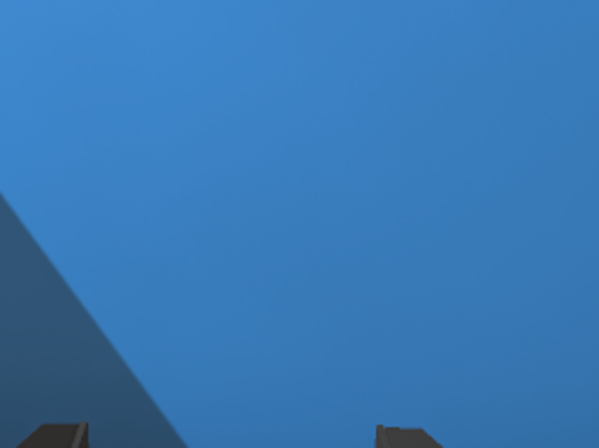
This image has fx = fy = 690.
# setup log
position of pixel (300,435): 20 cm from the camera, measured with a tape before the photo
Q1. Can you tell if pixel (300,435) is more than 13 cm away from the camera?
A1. Yep.

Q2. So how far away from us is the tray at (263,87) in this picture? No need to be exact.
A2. 17 cm.

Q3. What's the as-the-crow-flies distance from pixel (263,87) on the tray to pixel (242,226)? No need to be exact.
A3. 4 cm.

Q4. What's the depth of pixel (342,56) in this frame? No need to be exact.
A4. 16 cm.

